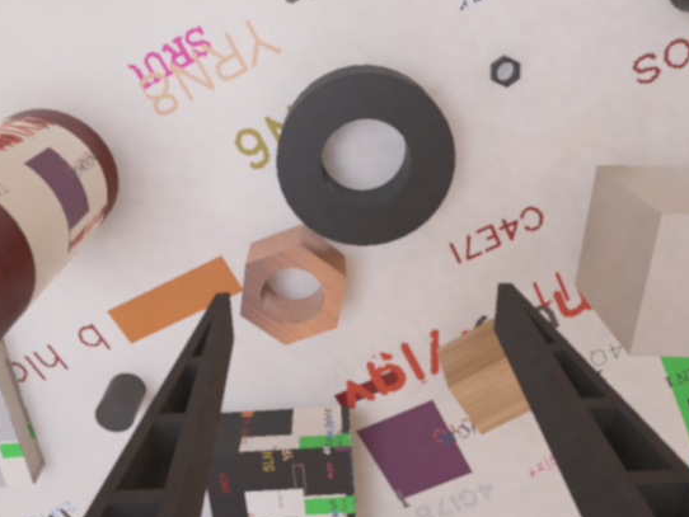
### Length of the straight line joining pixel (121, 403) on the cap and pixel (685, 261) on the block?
about 21.7 cm

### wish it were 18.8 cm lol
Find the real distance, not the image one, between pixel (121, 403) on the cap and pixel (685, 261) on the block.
about 21.7 cm

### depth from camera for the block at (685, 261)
about 20.7 cm

